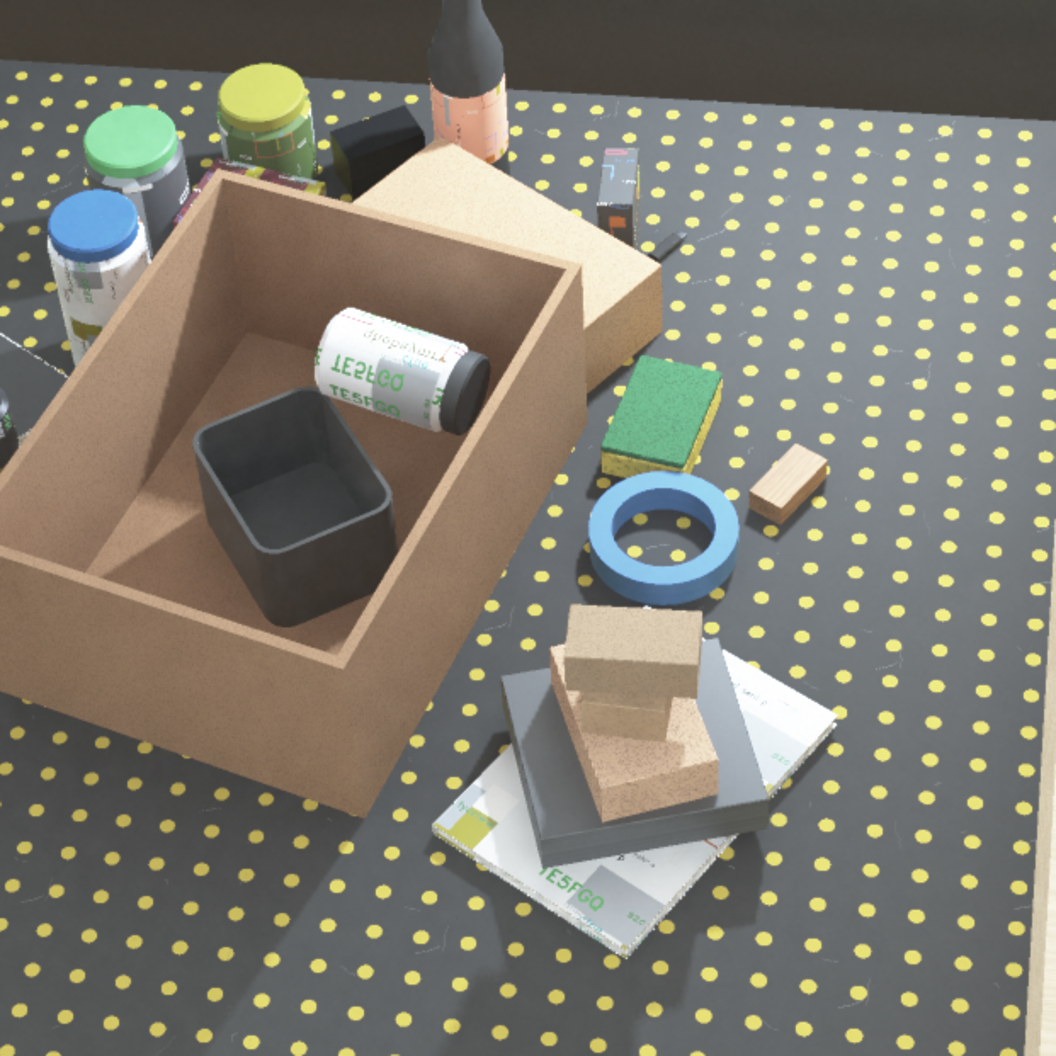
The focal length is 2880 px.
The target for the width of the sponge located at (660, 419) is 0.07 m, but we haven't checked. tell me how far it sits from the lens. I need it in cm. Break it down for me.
Real size ≈ 7.0 cm
Edge pixels: (619, 404), (702, 439)
Size in the image = √((702 - 619)² + (439 - 404)²) = 90 px
Distance from the camera = focal length × real size / size in the image = 2880 × 7.0 / 90 = 224.0 cm
